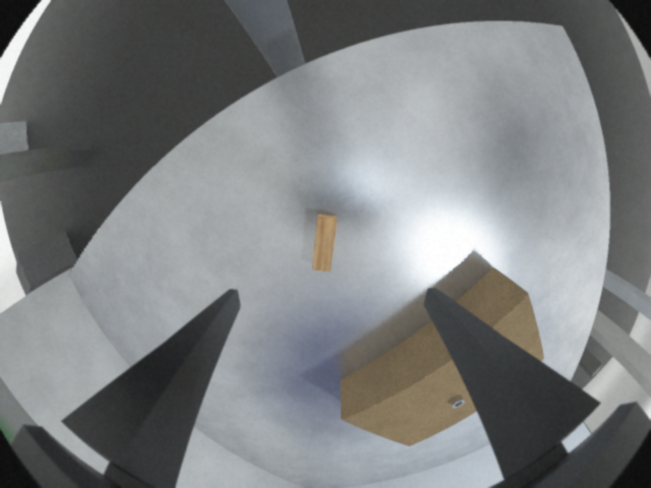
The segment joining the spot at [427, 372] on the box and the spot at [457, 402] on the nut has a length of 7.9 centimetres.
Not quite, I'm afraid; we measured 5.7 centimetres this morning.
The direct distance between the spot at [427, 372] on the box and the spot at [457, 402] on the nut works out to 5.7 centimetres.
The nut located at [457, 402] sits 14.6 centimetres from the camera.
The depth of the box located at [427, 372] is 14.3 centimetres.
